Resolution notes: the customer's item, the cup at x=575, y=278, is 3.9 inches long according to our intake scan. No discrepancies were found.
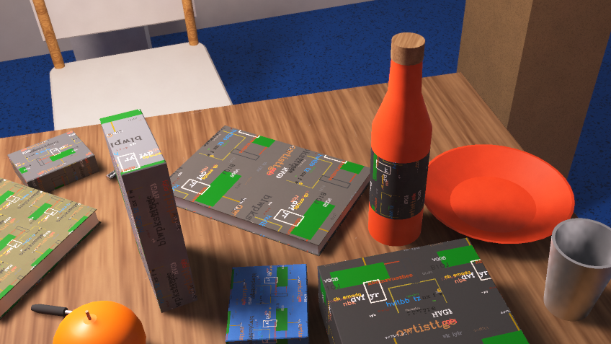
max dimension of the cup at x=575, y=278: 3.9 inches
